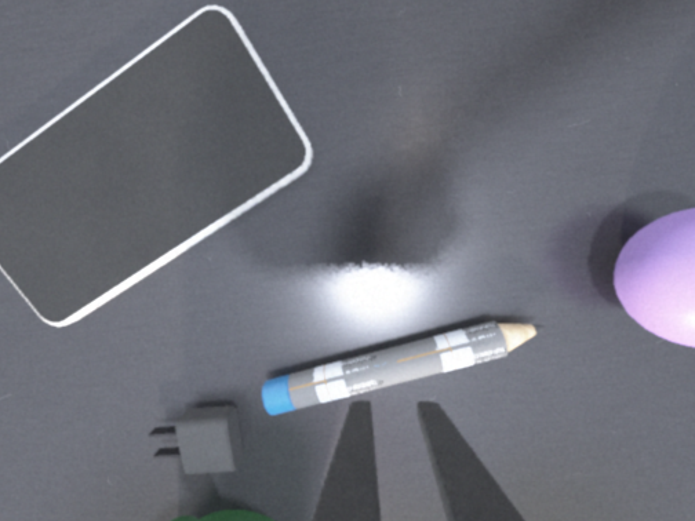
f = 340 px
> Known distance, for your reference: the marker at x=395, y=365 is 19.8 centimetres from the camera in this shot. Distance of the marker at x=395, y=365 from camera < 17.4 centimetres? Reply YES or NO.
NO.
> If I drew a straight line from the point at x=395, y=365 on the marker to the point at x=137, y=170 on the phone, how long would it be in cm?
I get 18.5 centimetres.
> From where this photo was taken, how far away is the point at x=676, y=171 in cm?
19.8 centimetres.
